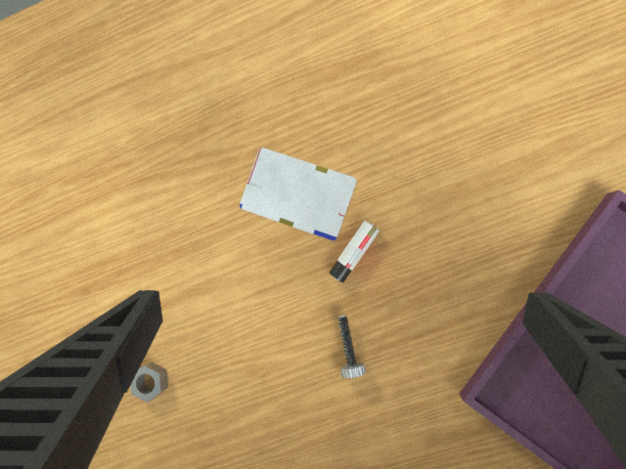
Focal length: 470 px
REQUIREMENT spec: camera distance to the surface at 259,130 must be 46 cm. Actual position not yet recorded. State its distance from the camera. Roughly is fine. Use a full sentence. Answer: The distance from the camera to the surface at 259,130 is 39 cm.
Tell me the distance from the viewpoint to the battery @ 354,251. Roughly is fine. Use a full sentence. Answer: The camera depth at the battery @ 354,251 is 36 cm.
